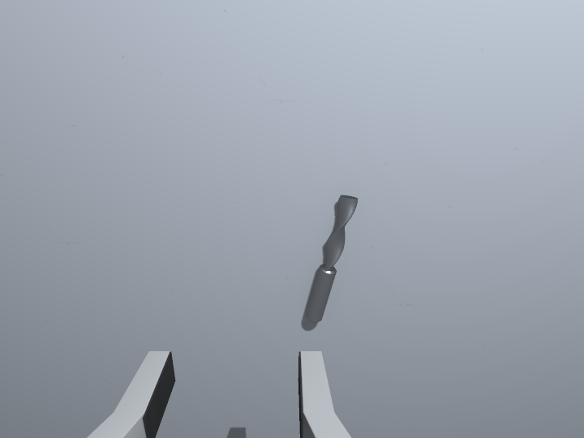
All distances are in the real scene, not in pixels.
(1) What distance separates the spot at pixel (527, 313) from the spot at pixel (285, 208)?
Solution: ~7.4 in
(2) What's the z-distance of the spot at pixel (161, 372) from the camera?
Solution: ~5.6 in
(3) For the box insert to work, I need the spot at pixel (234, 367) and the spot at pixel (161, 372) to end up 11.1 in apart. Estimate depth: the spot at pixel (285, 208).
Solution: ~9.2 in
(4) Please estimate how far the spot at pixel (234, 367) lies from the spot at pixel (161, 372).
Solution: ~5.7 in
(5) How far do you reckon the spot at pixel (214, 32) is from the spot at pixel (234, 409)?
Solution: ~10.4 in
